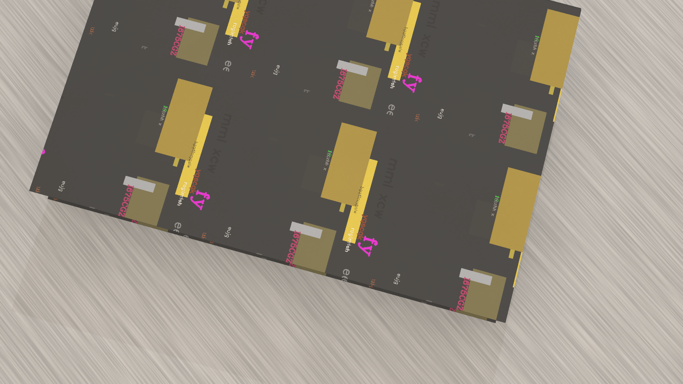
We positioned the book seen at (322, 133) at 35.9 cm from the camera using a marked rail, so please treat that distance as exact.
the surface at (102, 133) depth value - 35.9 cm.
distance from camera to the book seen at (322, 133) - 35.9 cm.
